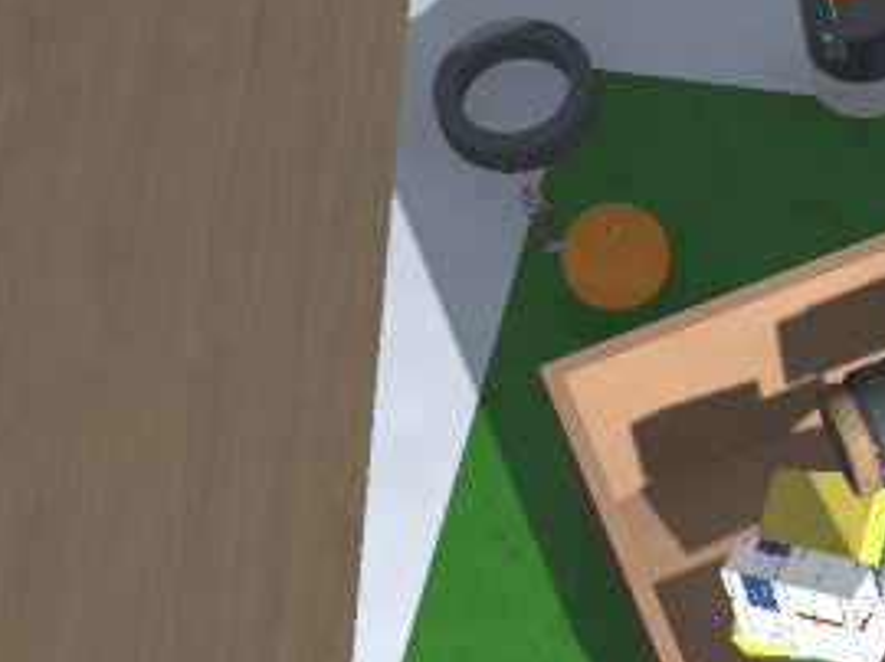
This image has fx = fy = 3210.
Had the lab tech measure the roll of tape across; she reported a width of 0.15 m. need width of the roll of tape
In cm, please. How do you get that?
Real span = 15.0 cm (from the question)
Answer: 15.0 cm
